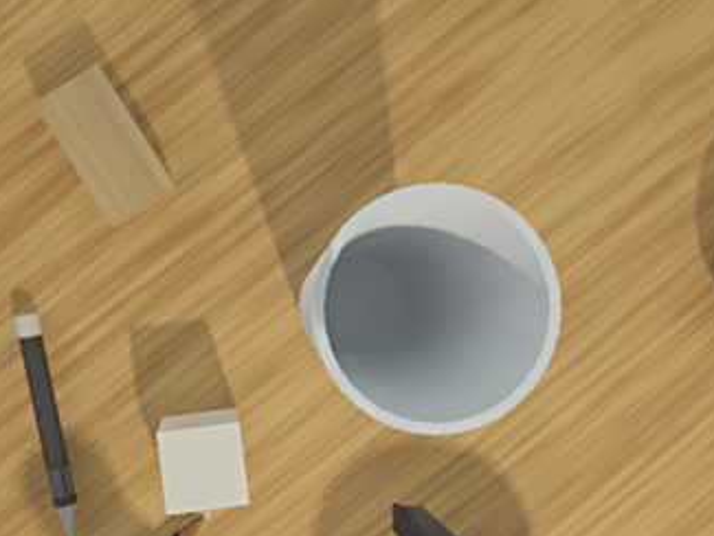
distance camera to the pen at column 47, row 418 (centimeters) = 23.6
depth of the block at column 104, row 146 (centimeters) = 24.1
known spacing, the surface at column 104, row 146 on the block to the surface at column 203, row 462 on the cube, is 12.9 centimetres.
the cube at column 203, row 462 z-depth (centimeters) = 22.9
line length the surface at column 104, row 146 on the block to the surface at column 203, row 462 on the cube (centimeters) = 12.9
